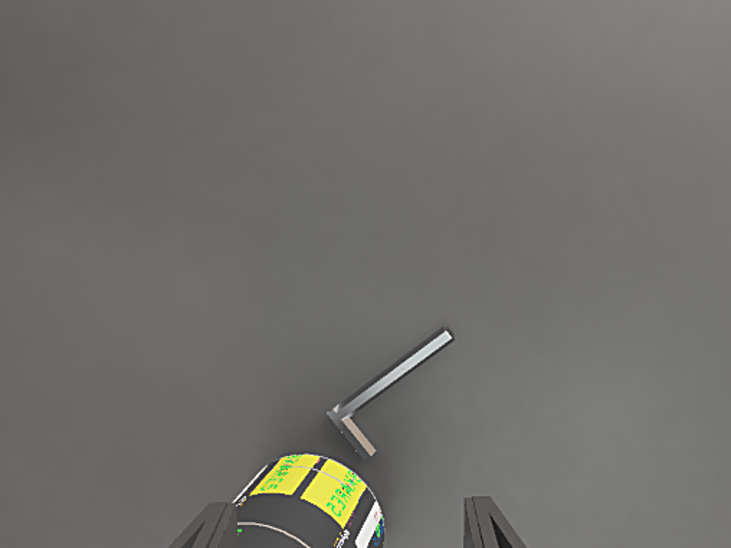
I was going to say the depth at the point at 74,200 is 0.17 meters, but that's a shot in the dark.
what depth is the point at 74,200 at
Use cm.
I'd say 35.6 centimeters.
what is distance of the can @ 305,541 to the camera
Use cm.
Close to 28.1 centimeters.
